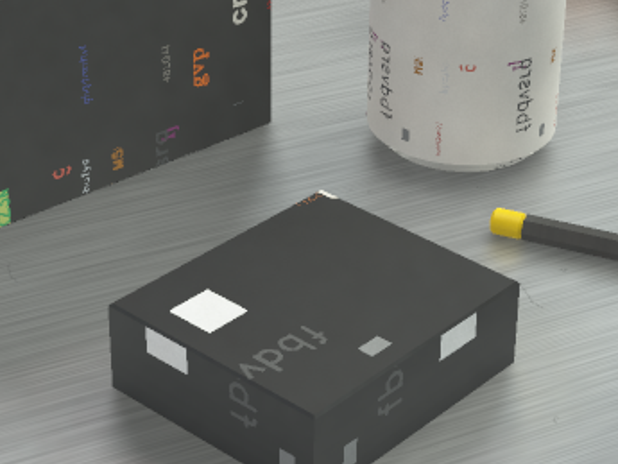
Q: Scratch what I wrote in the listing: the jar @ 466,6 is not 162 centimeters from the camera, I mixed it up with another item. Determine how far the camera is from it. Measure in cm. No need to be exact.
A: 58 centimeters
